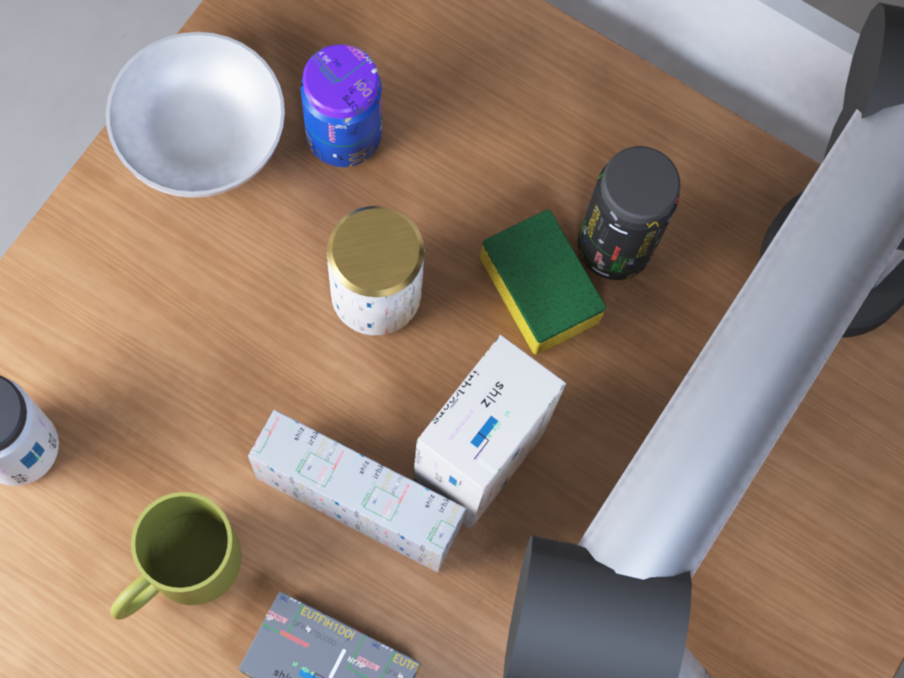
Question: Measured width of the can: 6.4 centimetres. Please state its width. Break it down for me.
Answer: True size ≈ 6.4 cm (as stated)
No estimate is needed, so the answer is 6.4 cm.
